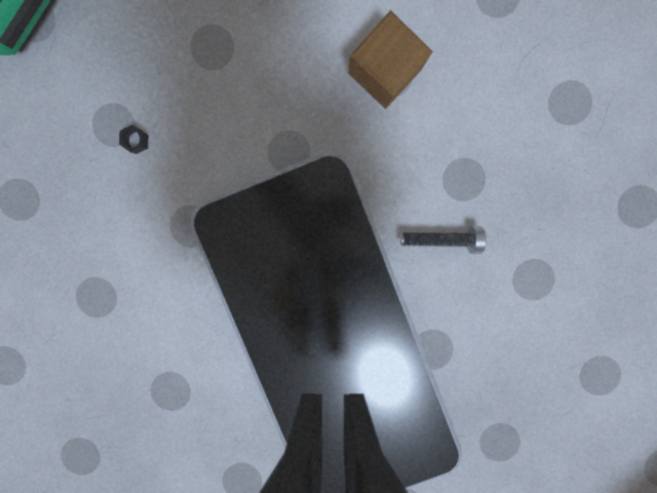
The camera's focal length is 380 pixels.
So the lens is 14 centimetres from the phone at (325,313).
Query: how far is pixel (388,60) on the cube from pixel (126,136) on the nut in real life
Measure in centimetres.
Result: 9.7 centimetres
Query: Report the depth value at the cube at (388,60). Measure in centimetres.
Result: 12.1 centimetres
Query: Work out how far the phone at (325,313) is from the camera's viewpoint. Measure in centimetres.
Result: 14 centimetres
